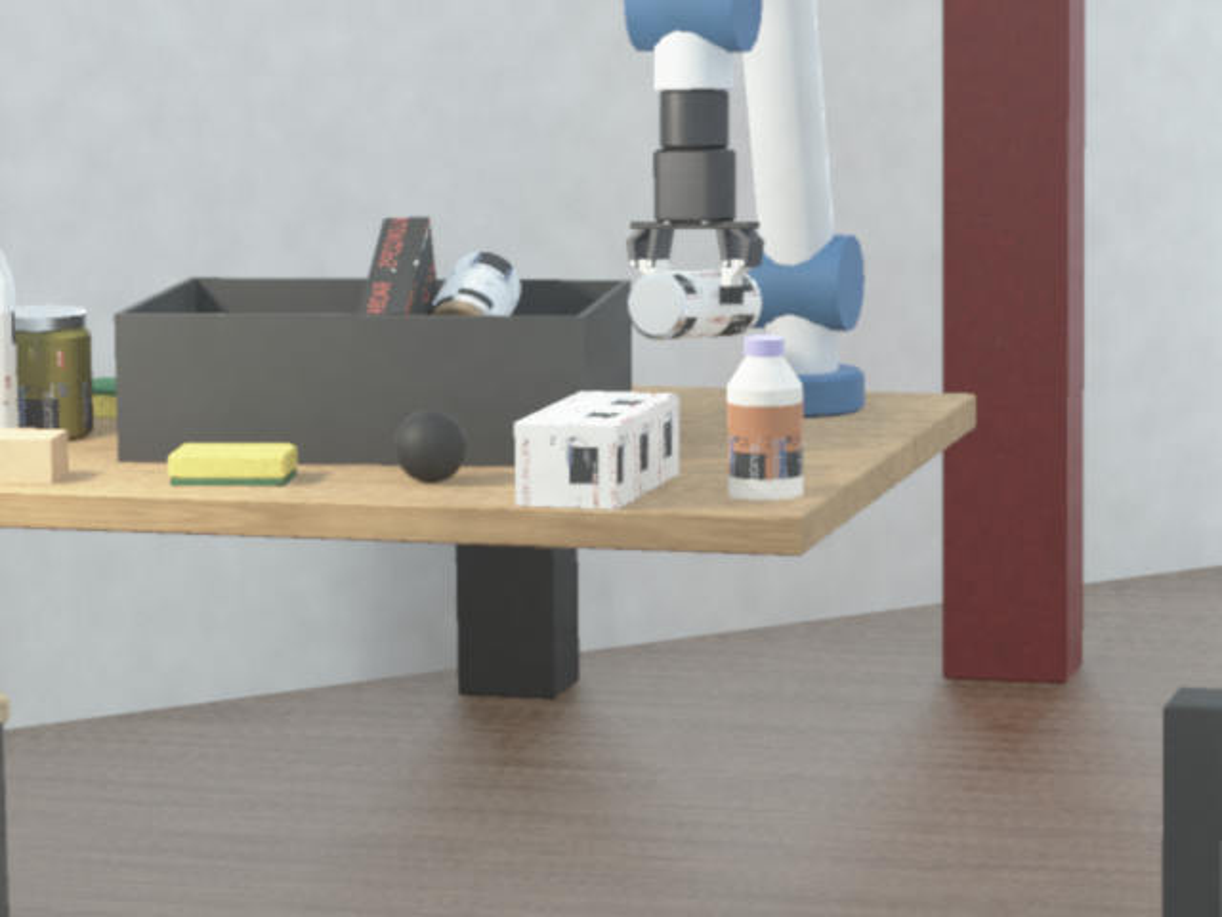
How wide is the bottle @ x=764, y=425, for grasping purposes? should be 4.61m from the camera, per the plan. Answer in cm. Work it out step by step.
Depth ≈ 354.2 cm
Endpoints: (728, 418), (800, 418)
Apparent size = 800 − 728 = 72 px
Focal length ≈ 4690 px
True size = depth × apparent size ÷ focal length = 354.2 × 72 ÷ 4690 = 5.4 cm
